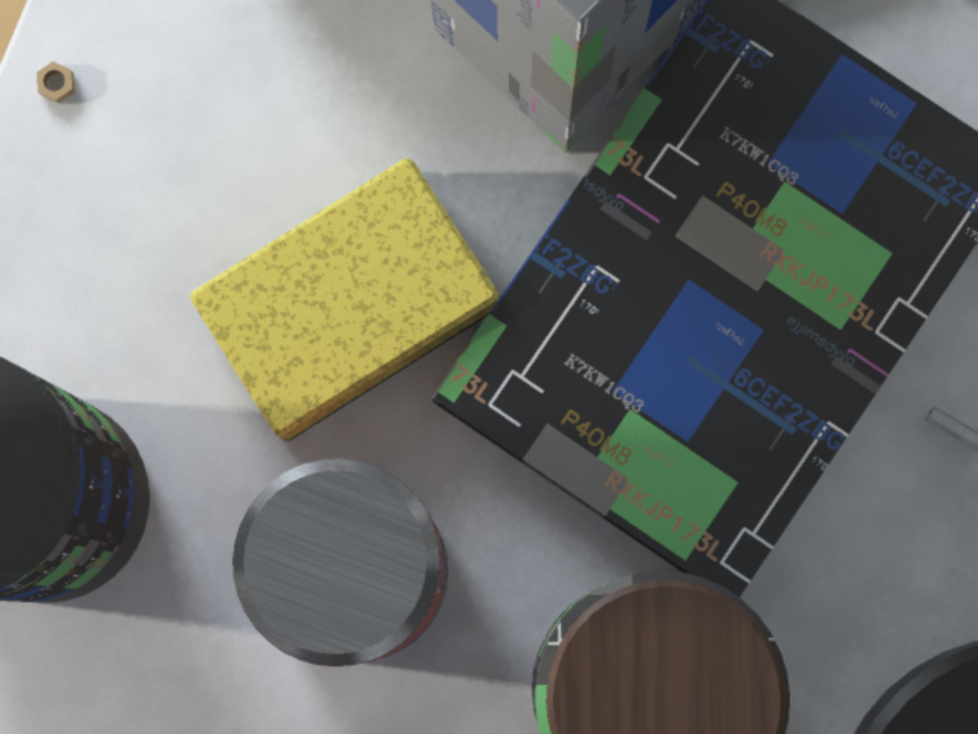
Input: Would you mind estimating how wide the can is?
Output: Close to 2.6 in.
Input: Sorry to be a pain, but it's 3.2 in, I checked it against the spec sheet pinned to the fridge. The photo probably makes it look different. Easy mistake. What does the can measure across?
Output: 3.2 in, going by the figure you gave.
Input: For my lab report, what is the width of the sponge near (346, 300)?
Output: 3 in wide.
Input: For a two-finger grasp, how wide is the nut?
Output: 0.7 in wide.
